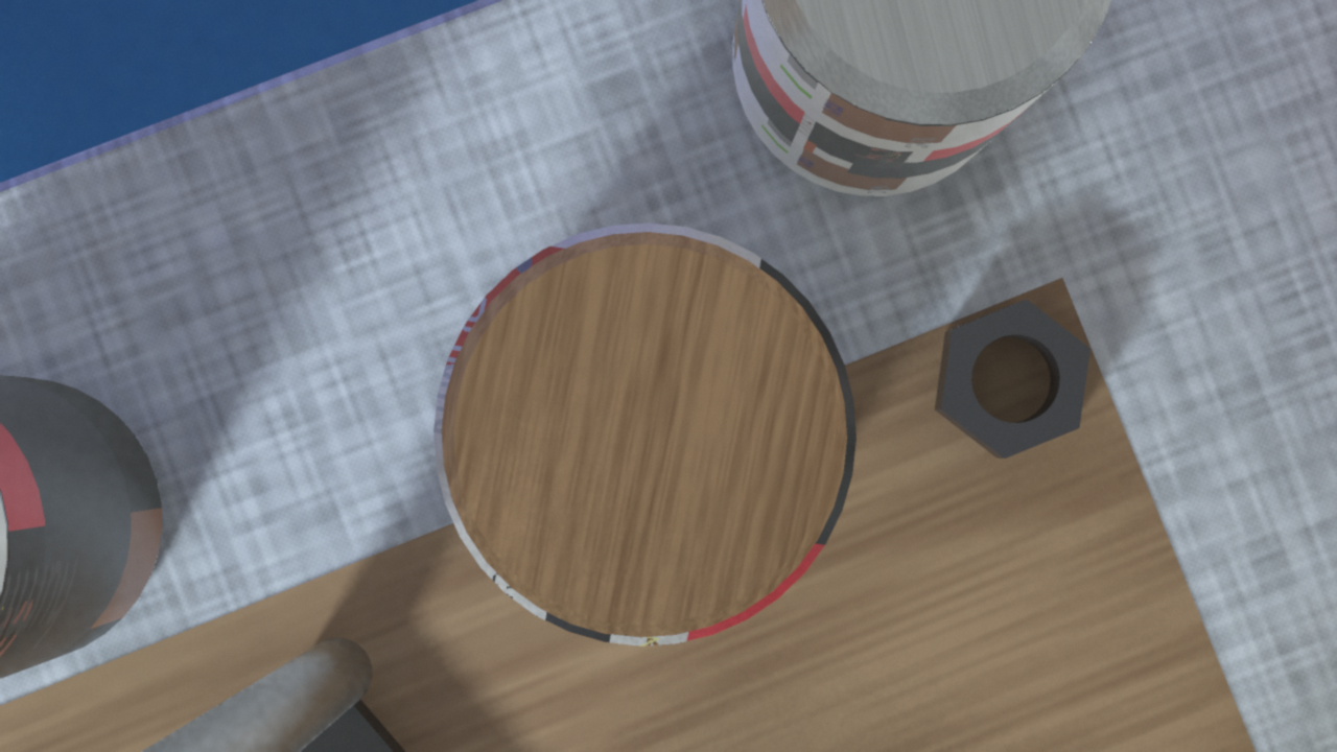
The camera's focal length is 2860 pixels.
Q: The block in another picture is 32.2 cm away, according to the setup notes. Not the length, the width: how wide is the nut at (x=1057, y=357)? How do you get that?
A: Depth ≈ 52.5 cm
Endpoints: (936, 410), (1089, 348)
Apparent size = sqrt((1089 - 936)^2 + (410 - 348)^2) = 165 px
Real size = depth * apparent size / focal length = 52.5 * 165 / 2860 = 3.0 cm
